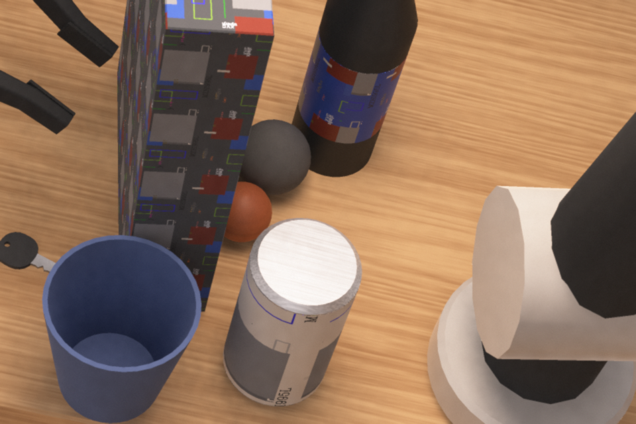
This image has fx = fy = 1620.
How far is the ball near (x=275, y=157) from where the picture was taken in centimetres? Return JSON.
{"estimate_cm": 106.9}
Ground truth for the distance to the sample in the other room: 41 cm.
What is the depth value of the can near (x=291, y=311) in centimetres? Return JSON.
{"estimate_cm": 92.1}
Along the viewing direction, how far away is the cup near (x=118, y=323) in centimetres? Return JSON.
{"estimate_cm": 101.5}
